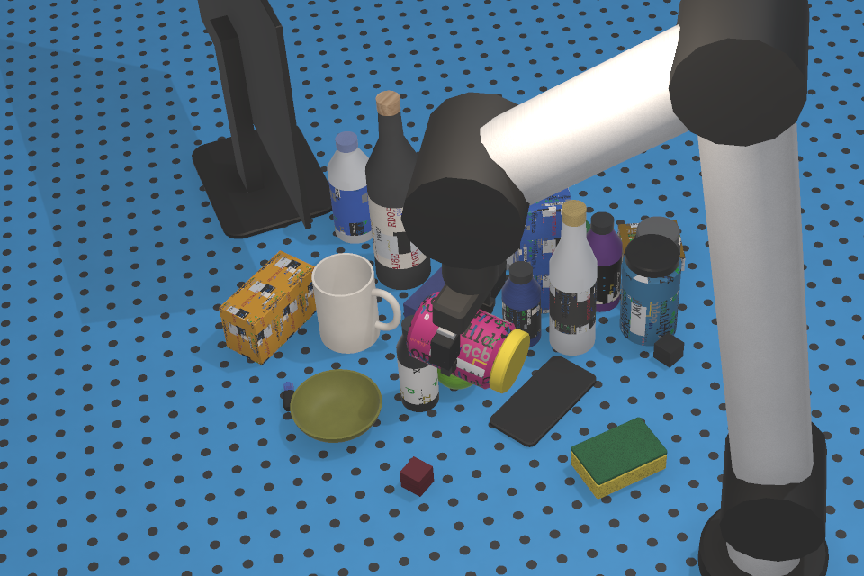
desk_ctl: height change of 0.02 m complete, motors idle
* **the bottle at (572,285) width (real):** 0.06 m
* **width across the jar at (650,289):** 0.07 m
